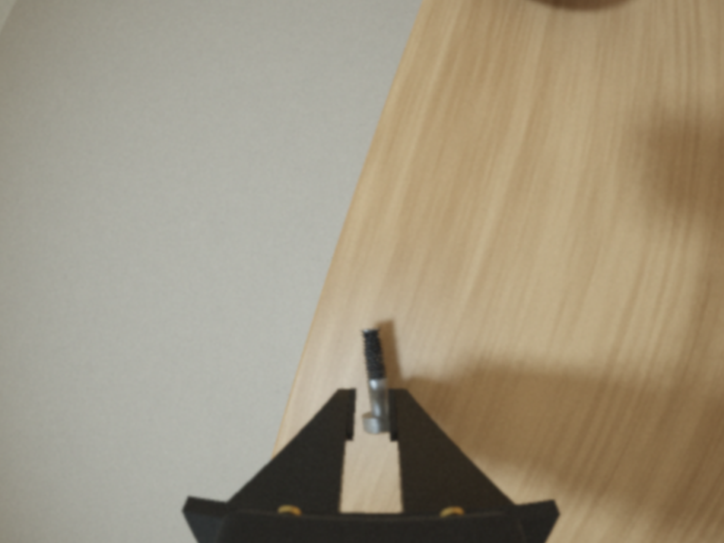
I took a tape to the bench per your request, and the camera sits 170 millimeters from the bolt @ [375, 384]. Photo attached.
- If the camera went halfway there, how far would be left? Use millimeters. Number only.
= 85
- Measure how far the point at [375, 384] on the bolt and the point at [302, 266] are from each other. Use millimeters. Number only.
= 963
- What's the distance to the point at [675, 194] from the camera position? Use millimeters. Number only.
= 142
